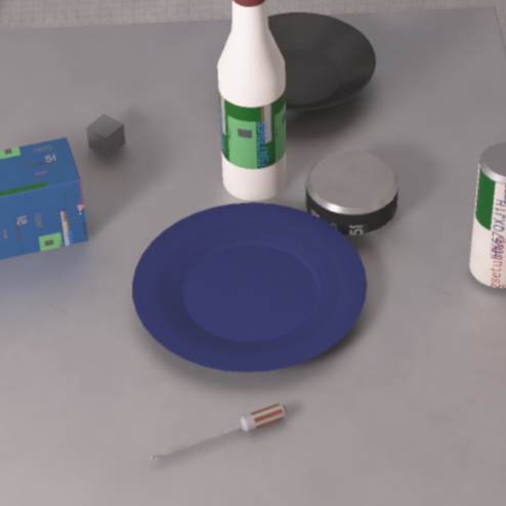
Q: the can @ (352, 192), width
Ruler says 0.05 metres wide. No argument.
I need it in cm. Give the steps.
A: True size = 5.0 cm, as given
No estimate is needed, so the answer is 5.0 cm.
